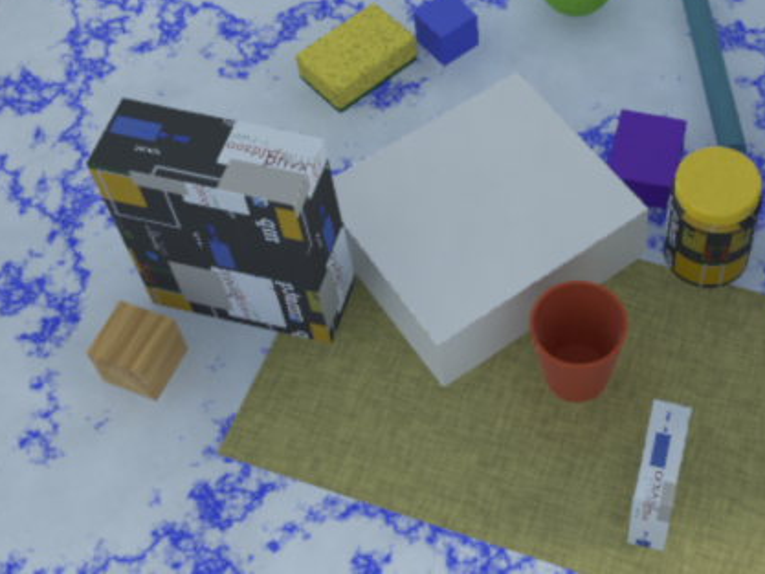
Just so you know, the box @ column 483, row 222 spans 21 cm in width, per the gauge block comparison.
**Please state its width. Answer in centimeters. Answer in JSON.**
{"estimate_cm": 21}

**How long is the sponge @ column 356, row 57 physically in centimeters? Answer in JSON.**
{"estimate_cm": 9.9}

